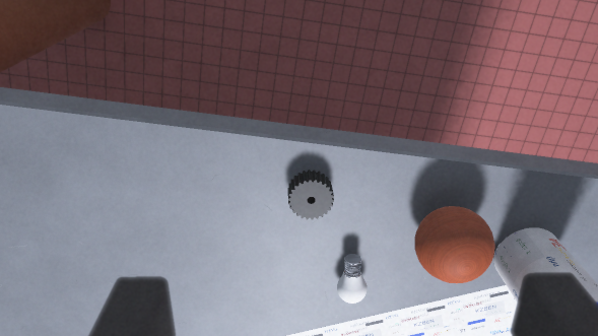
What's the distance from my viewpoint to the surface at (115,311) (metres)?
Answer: About 0.084 m
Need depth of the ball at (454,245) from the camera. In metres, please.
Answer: About 0.335 m
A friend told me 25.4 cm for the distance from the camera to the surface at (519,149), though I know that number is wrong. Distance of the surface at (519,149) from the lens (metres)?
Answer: About 1.101 m
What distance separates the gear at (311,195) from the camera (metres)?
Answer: About 0.352 m
